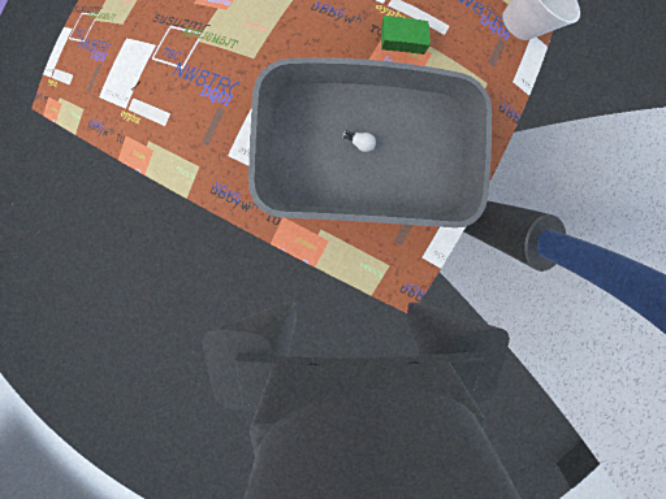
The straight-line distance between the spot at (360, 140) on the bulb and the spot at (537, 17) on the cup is 31 cm.
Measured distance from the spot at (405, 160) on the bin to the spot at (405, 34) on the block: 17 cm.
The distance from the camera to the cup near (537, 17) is 22 cm.
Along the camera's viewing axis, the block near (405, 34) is 29 cm out.
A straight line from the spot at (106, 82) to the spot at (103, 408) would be 271 cm long.
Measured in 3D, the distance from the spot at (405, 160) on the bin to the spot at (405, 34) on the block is 17 cm.
